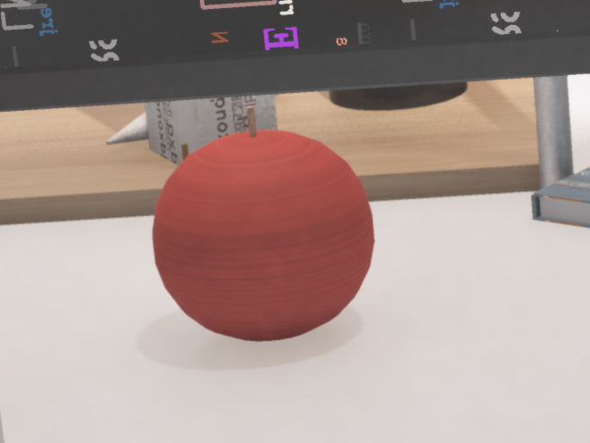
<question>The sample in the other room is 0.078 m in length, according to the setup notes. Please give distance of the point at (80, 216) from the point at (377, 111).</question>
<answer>0.151 m</answer>
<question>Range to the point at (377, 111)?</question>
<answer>1.109 m</answer>
